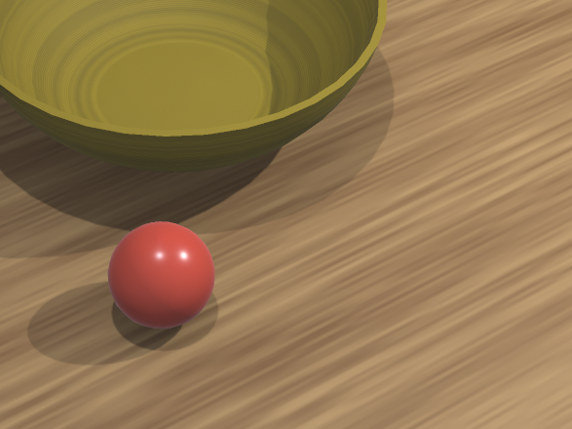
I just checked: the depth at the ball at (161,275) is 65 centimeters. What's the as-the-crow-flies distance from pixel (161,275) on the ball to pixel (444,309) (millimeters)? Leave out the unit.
136
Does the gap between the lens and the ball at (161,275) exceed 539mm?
yes
